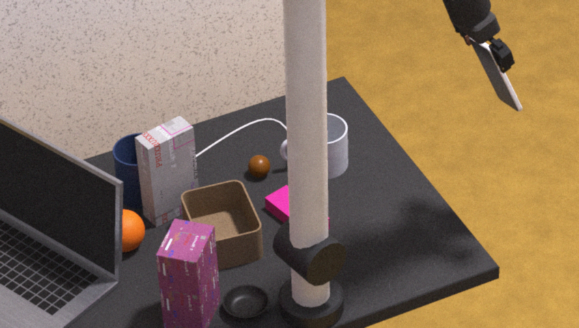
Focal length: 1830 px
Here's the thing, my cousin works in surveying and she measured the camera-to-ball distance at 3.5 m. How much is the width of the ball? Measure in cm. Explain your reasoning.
Distance from the camera = 350.0 cm (given)
Endpoints: (248, 166), (270, 166)
Apparent size = 270 - 248 = 22 px
Actual size = distance from the camera · apparent size / focal length = 350.0 · 22 / 1830 = 4.2 cm
